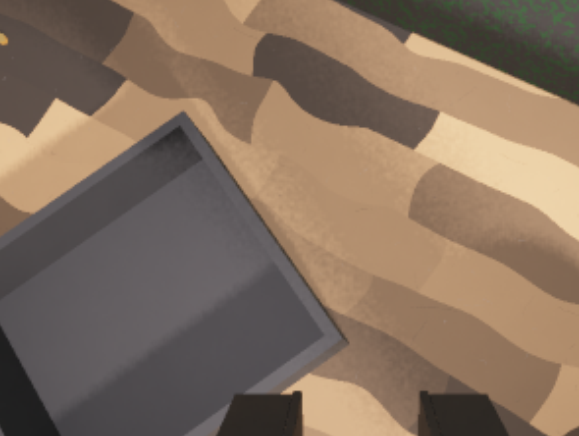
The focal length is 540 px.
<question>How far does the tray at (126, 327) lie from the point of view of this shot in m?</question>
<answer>0.292m</answer>
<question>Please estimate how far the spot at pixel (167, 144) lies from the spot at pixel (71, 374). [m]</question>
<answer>0.13m</answer>
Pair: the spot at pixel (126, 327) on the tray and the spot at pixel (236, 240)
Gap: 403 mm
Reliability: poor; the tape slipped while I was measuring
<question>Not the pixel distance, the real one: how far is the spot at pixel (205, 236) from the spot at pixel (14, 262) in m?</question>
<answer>0.095m</answer>
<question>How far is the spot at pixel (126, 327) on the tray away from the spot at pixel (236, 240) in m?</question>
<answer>0.074m</answer>
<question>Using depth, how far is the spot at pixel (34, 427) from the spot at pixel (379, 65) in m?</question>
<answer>0.26m</answer>
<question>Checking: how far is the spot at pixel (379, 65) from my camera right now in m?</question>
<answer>0.311m</answer>
